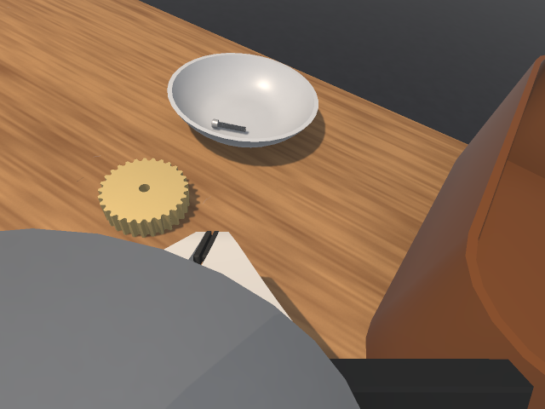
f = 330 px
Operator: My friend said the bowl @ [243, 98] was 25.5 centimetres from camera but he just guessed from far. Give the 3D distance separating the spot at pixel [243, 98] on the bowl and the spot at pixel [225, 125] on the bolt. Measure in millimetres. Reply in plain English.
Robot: The distance from the spot at pixel [243, 98] on the bowl to the spot at pixel [225, 125] on the bolt is 43 mm.
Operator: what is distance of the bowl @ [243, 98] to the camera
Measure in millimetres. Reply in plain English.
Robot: The range from the camera to the bowl @ [243, 98] is 260 mm.
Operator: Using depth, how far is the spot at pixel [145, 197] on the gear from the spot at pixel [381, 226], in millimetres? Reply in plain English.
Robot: The Euclidean distance from the spot at pixel [145, 197] on the gear to the spot at pixel [381, 226] measures 141 mm.
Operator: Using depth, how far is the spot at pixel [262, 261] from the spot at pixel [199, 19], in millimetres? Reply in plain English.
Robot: The straight-line distance between the spot at pixel [262, 261] and the spot at pixel [199, 19] is 2103 mm.
